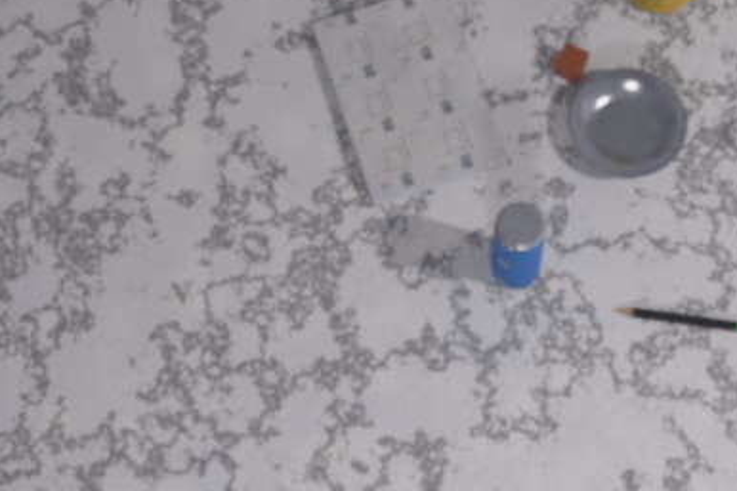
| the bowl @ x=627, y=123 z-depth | 2.4 m |
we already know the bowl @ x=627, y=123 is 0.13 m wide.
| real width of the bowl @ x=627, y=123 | 0.13 m |
